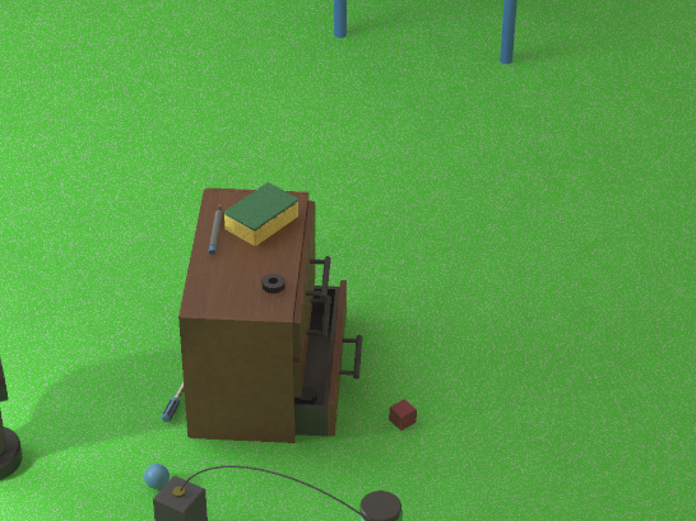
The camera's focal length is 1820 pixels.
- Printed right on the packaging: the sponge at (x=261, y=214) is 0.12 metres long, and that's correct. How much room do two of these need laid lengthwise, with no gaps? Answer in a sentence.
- Going by the figure you gave, it's 0.24 metres.
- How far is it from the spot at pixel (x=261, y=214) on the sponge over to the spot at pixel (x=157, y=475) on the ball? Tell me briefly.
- 0.47 metres
